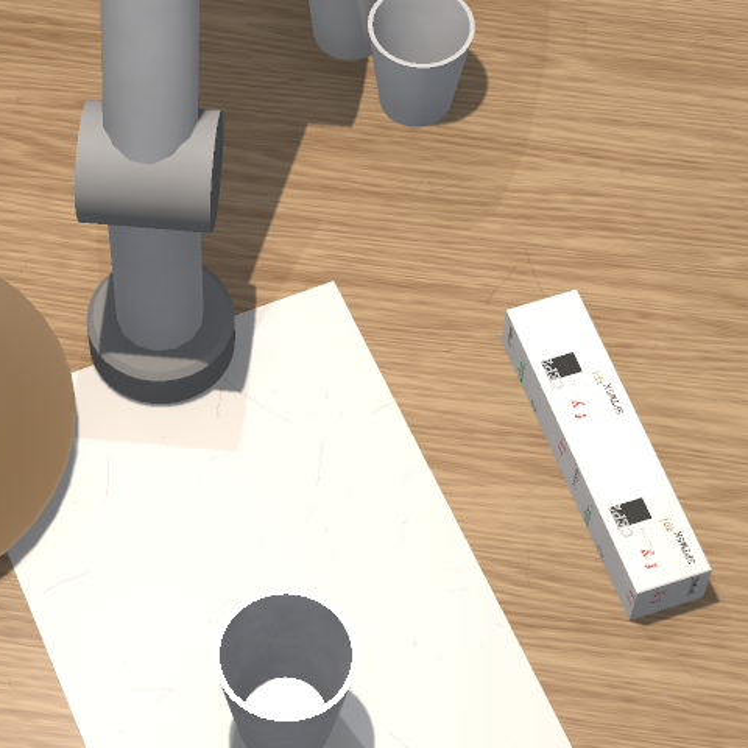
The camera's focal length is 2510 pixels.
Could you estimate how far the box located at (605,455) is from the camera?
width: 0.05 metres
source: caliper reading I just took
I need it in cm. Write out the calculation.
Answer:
True size = 5.0 cm (as stated)
Edge pixels: (563, 472), (645, 434)
Apparent size = √((645 - 563)² + (472 - 434)²) = 90 px
Depth = focal length · true size / apparent size = 2510 · 5.0 / 90 = 139.4 cm
